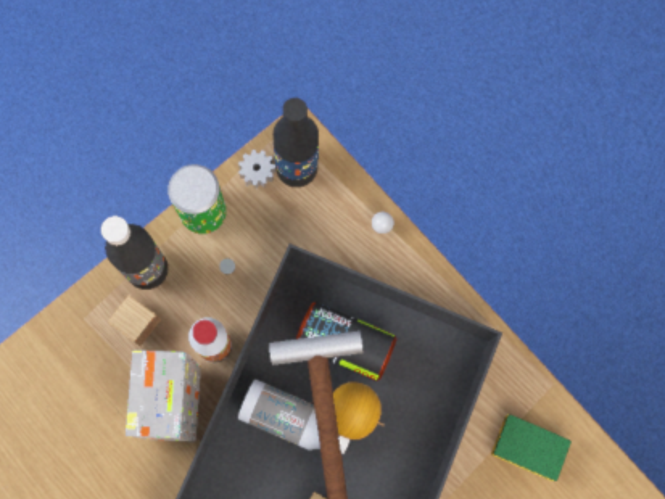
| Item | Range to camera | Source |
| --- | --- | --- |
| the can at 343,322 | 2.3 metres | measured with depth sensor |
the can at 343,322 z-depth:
2.3 metres
